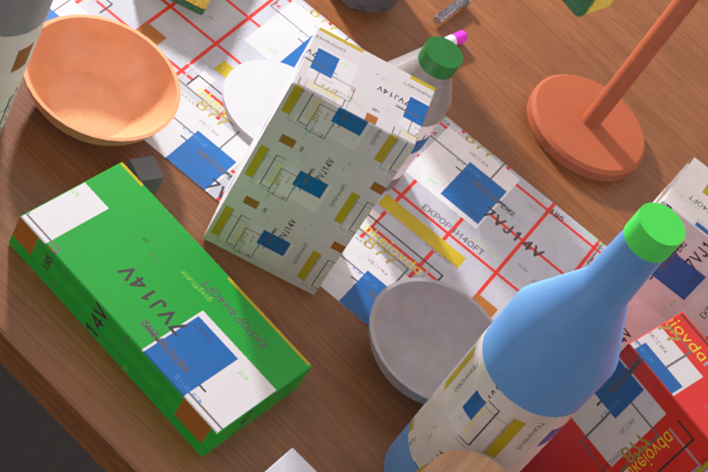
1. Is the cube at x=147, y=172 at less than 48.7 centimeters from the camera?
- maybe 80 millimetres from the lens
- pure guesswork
No
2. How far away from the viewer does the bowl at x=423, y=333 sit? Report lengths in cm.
126.4 centimeters
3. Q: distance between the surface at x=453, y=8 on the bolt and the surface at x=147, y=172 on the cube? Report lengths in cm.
37.9 centimeters
